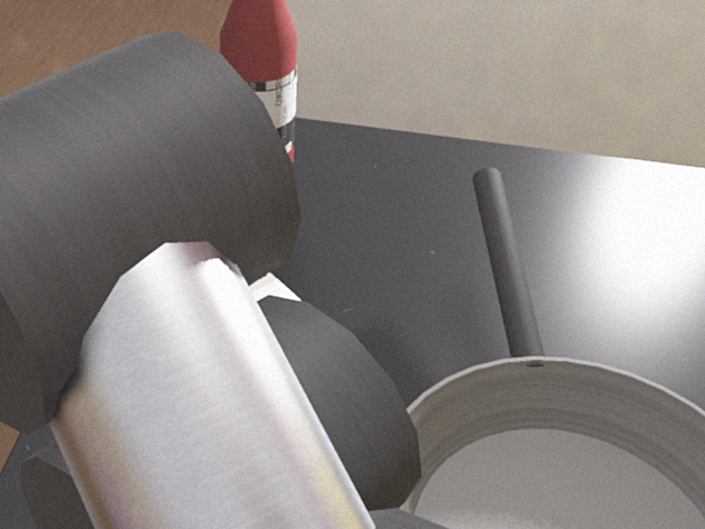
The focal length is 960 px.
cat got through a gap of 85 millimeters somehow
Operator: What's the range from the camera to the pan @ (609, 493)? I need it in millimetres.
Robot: The pan @ (609, 493) sits about 607 millimeters away.
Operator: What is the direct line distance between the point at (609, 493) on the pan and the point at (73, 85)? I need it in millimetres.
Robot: I'd say 435 millimeters.
